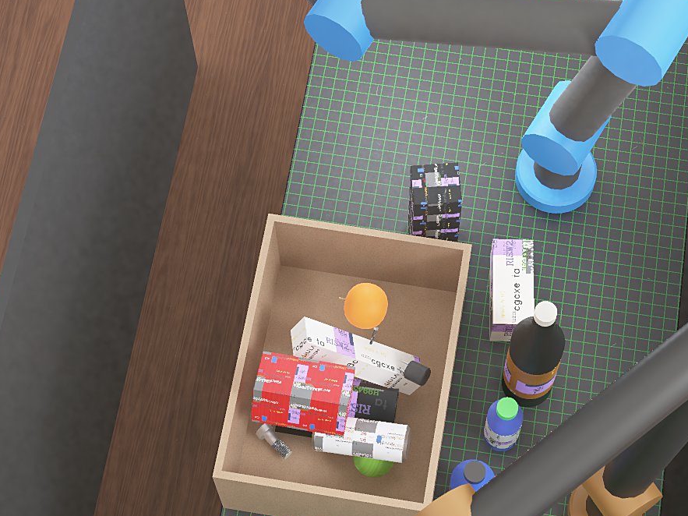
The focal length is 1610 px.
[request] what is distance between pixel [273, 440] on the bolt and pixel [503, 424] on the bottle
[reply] 0.34 m
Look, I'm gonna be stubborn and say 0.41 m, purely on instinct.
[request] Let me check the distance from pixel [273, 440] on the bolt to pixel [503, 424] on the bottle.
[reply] 0.34 m
